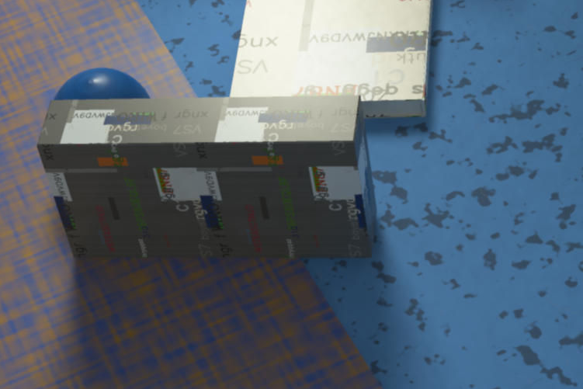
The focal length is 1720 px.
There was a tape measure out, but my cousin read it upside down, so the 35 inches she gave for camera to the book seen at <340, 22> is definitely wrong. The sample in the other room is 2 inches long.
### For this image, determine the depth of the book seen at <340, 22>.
45 inches

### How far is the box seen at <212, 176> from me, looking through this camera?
38.4 inches

